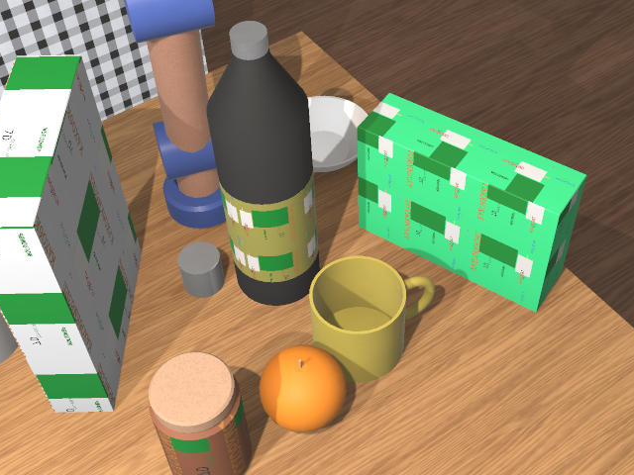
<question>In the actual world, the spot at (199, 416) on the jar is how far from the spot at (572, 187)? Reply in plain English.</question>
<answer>15.2 inches or so.</answer>
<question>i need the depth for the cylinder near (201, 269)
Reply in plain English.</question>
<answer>Approximately 36.3 inches.</answer>
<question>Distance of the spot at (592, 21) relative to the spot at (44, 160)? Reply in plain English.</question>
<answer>They're about 86.2 inches apart.</answer>
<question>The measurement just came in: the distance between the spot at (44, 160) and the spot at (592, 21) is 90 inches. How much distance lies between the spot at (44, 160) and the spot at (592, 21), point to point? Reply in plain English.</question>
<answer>It comes to 90 inches.</answer>
